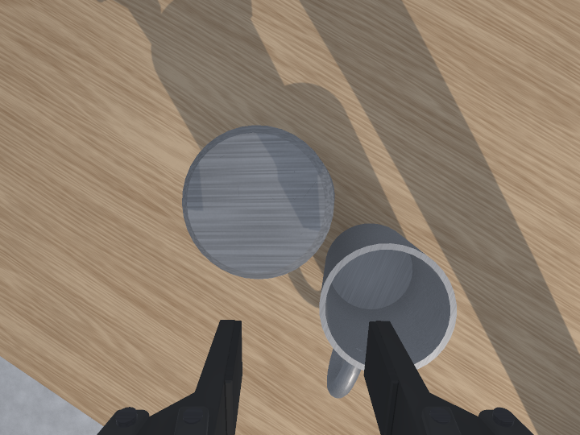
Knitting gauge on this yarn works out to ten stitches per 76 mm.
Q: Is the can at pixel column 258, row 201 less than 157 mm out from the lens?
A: no
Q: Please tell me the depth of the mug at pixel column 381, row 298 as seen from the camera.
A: 292 mm
